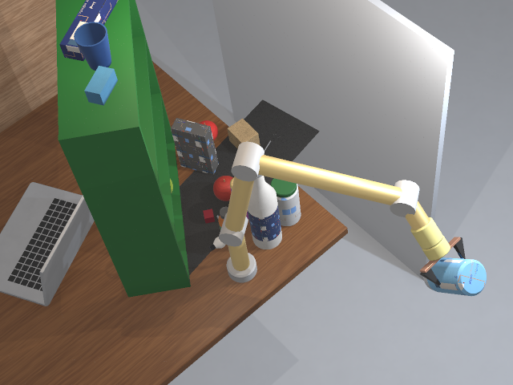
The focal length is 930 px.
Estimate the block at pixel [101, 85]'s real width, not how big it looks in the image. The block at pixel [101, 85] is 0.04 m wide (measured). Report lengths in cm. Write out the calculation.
Physical size ~ 4.0 cm, as given
There's nothing to calculate: the width is 4.0 cm.
